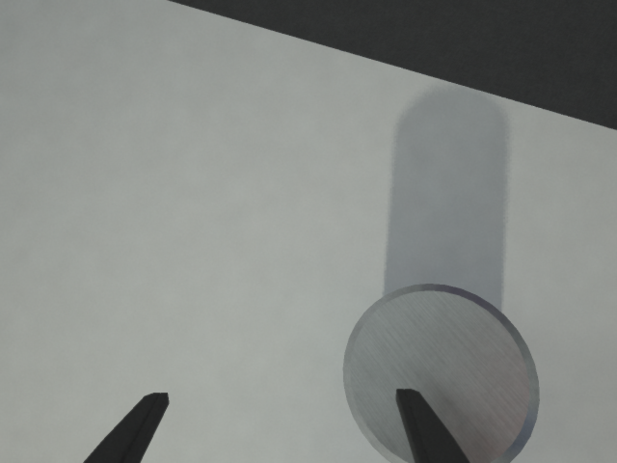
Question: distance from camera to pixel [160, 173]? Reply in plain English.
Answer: Pixel [160, 173] is at a depth of 0.387 m.

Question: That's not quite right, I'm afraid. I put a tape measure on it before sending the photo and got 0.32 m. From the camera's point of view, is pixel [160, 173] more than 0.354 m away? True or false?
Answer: false

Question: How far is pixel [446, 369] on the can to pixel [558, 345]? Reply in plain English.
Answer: Going straight from pixel [446, 369] on the can to pixel [558, 345] covers 0.108 m.

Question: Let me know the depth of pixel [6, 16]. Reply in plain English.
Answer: The depth of pixel [6, 16] is 0.519 m.

